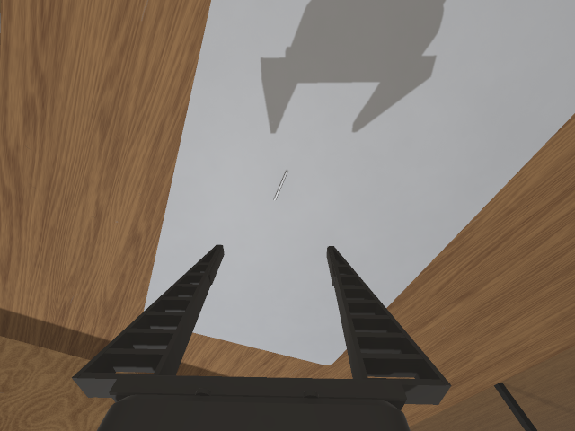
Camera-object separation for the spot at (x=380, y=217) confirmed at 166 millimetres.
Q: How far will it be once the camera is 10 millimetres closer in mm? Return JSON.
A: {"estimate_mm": 156}
